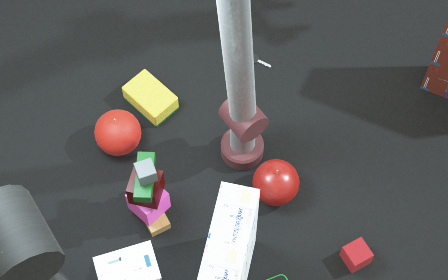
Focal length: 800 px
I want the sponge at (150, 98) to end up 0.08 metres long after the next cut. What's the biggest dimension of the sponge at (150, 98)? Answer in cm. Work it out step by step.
Distance ≈ 149.2 cm
Endpoints: (130, 79), (170, 115)
Apparent span = sqrt((170 - 130)^2 + (115 - 79)^2) = 54 px
Physical span = distance * apparent span / focal length = 149.2 * 54 / 800 = 10.1 cm
